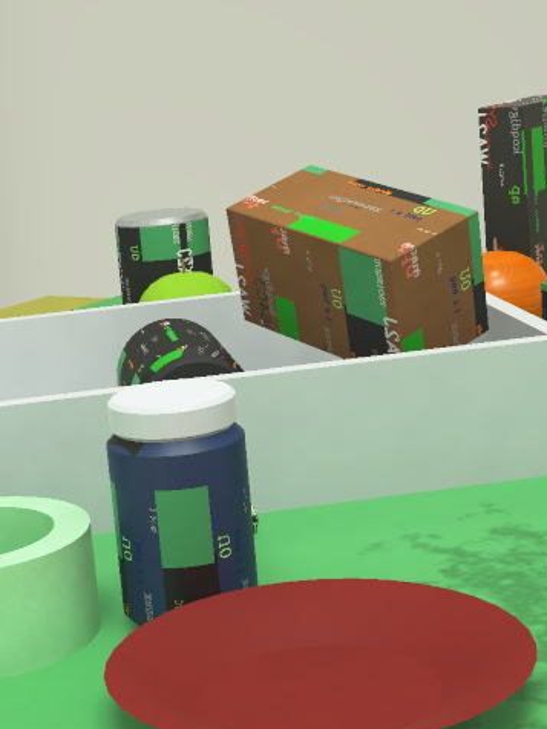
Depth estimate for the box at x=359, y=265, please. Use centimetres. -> Its depth is about 89.6 cm.
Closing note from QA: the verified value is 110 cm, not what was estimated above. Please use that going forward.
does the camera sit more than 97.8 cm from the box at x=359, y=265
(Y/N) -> Y
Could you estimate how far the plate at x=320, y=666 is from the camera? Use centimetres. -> The depth is 80.5 cm.
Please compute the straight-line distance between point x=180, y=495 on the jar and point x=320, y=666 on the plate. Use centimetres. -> I get 11.5 cm.
